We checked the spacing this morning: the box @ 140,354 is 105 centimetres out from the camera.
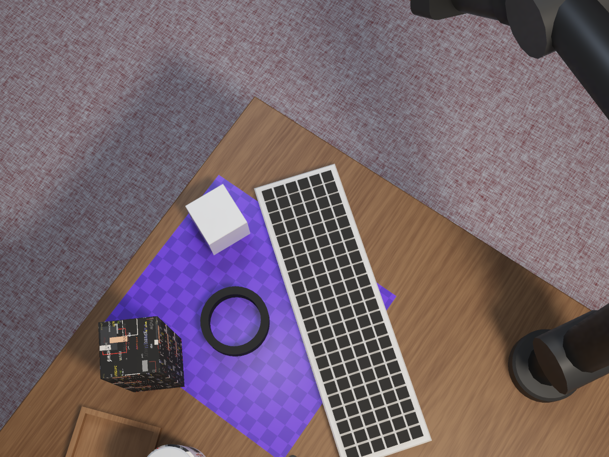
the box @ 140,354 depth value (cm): 105
